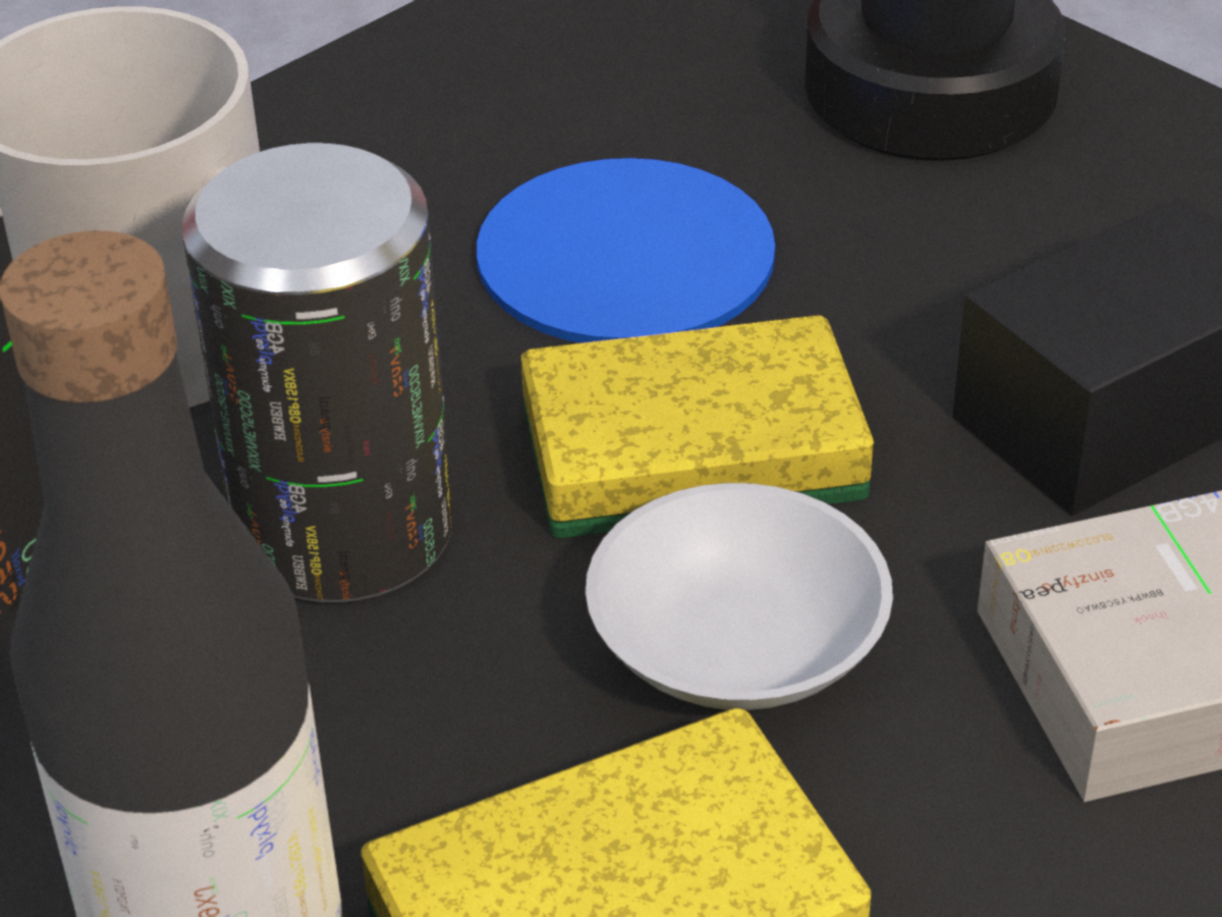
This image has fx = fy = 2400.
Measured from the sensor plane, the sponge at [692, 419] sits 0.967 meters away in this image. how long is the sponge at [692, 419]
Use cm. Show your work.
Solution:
Depth ≈ 96.7 cm, as given
Edge pixels: (531, 445), (859, 404)
Size in pixels = √((859 − 531)² + (445 − 404)²) = 331 px
Physical size = depth × size in pixels ÷ focal length = 96.7 × 331 ÷ 2400 = 13.3 cm
